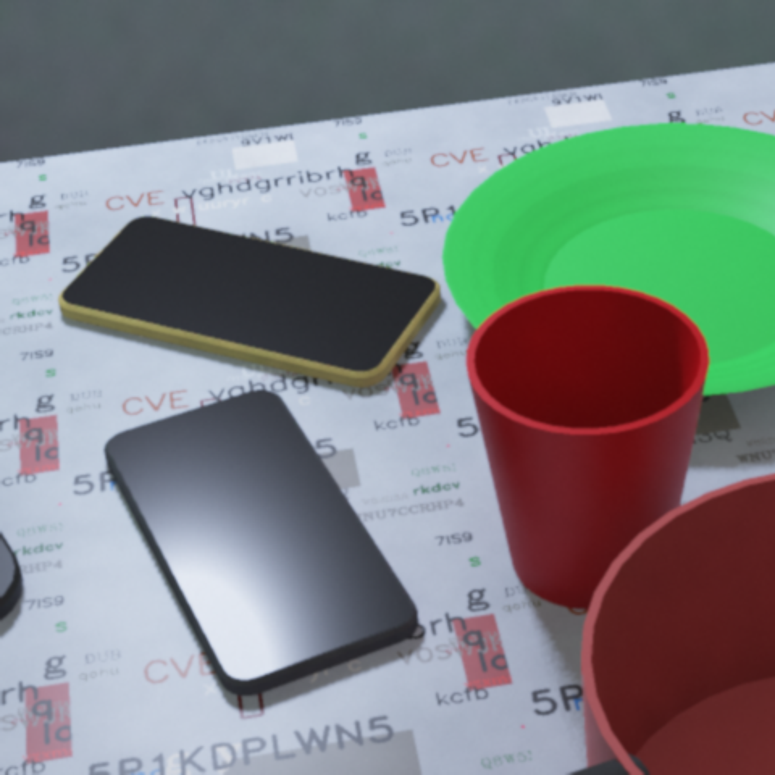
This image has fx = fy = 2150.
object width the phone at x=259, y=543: 3 inches
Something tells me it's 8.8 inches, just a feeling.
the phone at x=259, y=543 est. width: 3 inches
